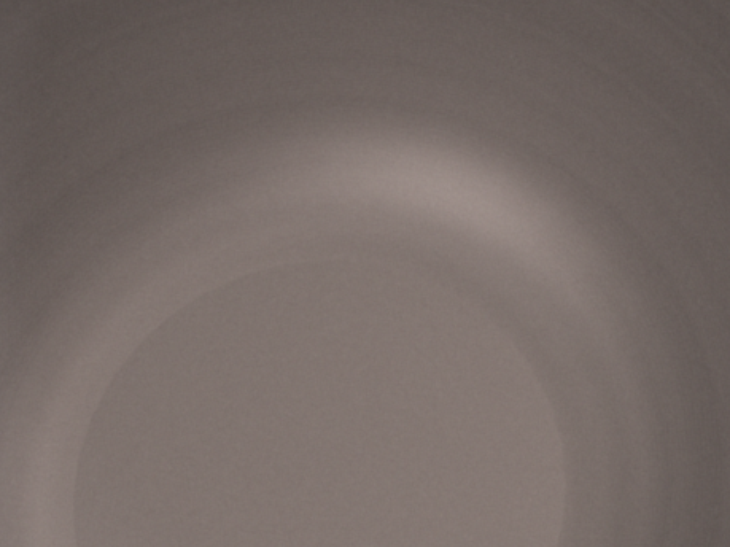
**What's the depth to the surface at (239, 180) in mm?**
386

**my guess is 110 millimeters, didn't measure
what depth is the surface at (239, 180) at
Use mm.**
386

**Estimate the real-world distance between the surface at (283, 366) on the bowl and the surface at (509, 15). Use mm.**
46

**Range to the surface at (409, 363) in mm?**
377

